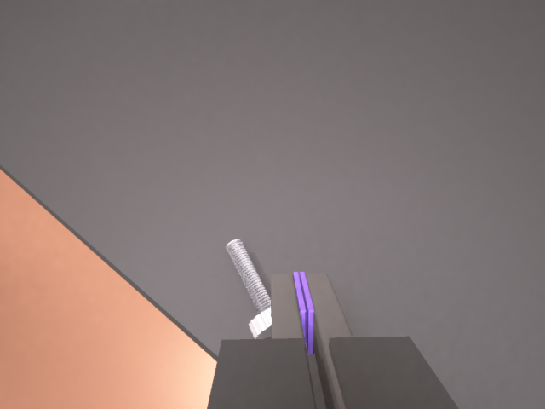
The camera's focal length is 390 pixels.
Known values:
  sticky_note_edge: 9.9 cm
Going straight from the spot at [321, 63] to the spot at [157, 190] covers 12.7 cm.
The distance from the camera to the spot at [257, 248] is 19.1 cm.
